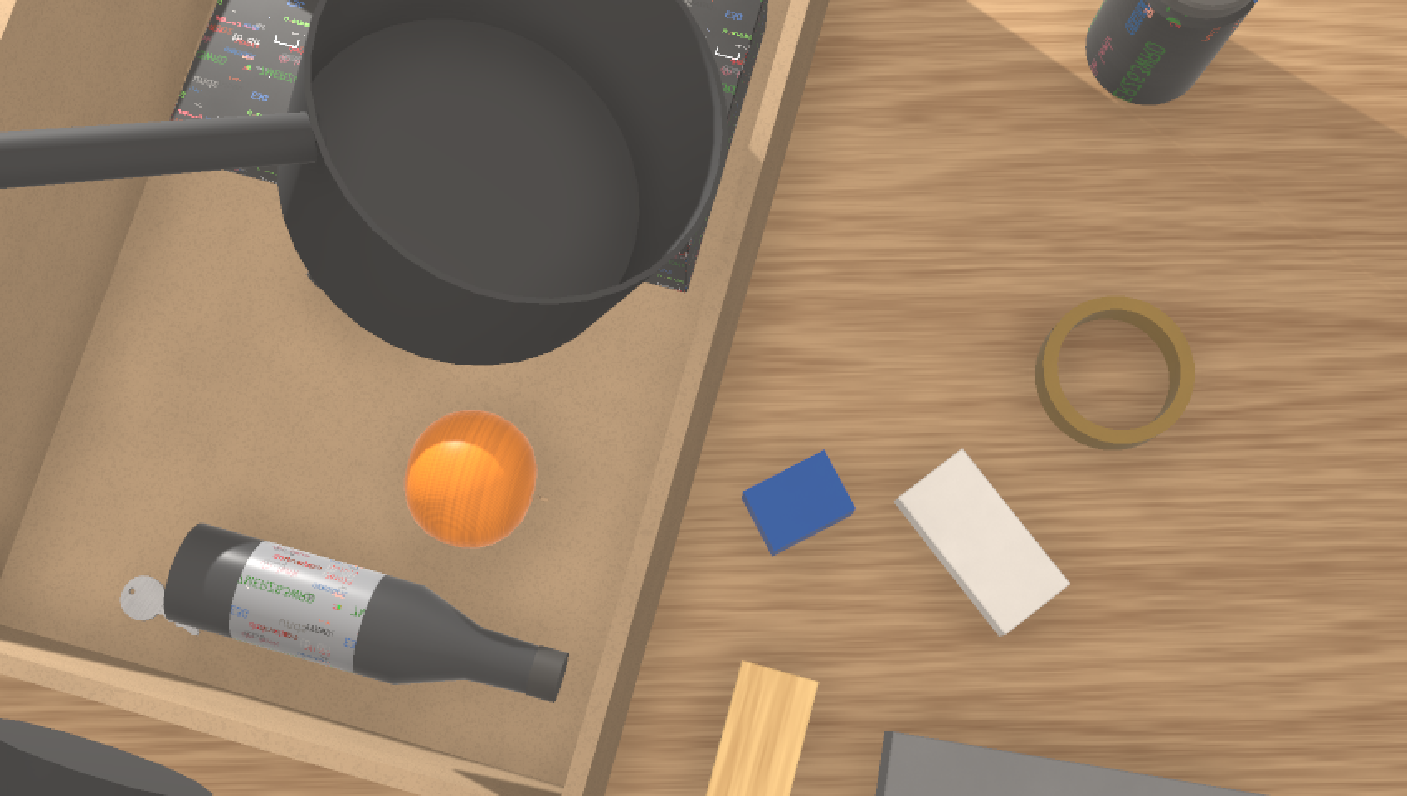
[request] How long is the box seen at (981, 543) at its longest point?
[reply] The longest visible dimension of the box seen at (981, 543) is 10.1 cm.
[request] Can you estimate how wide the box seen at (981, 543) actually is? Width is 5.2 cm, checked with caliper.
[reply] For the box seen at (981, 543), the width is 5.2 cm.
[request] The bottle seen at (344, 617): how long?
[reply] The overall length of the bottle seen at (344, 617) works out to 23.5 cm.
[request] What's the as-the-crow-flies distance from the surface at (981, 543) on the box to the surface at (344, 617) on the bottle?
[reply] A string stretched from the surface at (981, 543) on the box to the surface at (344, 617) on the bottle would measure 38 cm.
